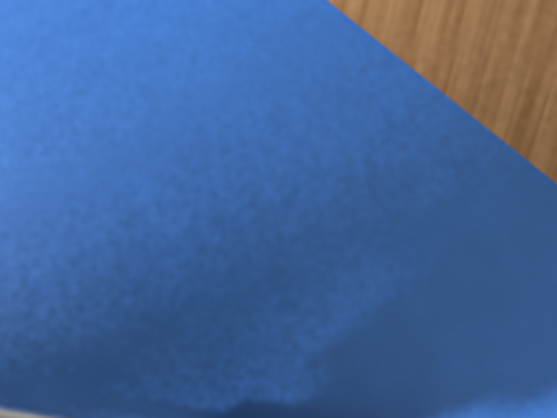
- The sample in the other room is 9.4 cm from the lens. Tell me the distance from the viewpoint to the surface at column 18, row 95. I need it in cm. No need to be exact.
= 14
